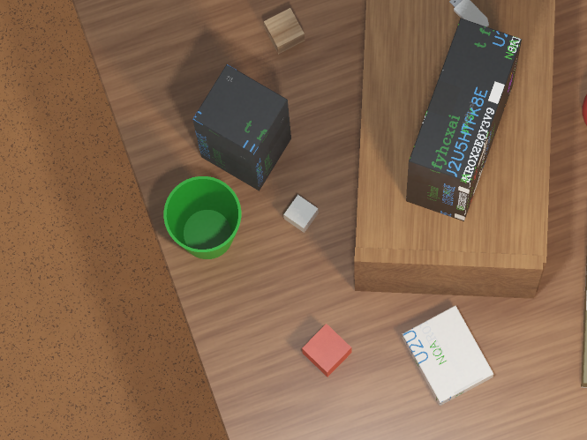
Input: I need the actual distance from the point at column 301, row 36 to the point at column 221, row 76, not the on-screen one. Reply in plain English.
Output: As the crow flies, the point at column 301, row 36 to the point at column 221, row 76 is 0.21 m.
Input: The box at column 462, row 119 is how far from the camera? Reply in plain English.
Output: The box at column 462, row 119 has a depth from the camera of 3.28 m.
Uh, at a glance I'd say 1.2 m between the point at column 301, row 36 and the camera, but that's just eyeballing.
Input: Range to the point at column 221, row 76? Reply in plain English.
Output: The point at column 221, row 76 sits 3.49 m from the camera.
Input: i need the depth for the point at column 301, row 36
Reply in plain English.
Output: The range from the camera to the point at column 301, row 36 is 3.67 m.
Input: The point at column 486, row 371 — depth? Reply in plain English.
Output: The point at column 486, row 371 has a depth from the camera of 3.6 m.
